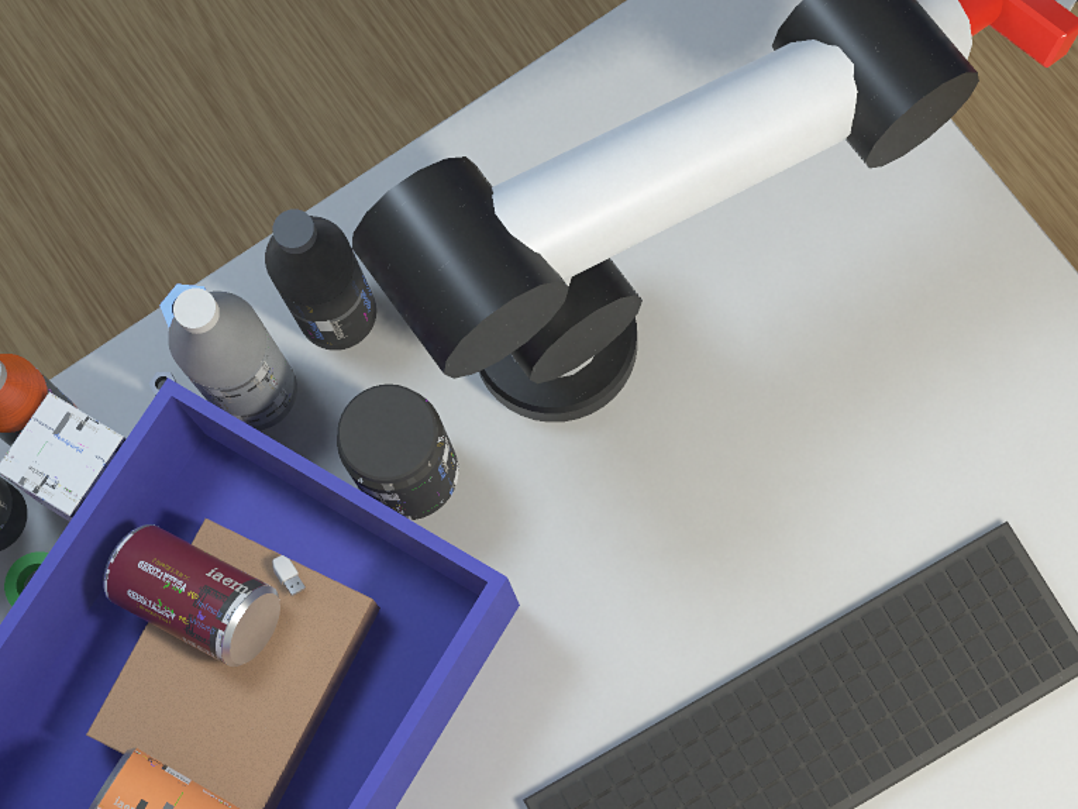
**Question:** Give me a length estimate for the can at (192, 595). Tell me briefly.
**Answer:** 0.13 m.

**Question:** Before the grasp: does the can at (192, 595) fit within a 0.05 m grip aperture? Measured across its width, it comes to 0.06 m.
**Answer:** nope

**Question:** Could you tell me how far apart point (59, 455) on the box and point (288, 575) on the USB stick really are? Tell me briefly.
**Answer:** 0.18 m

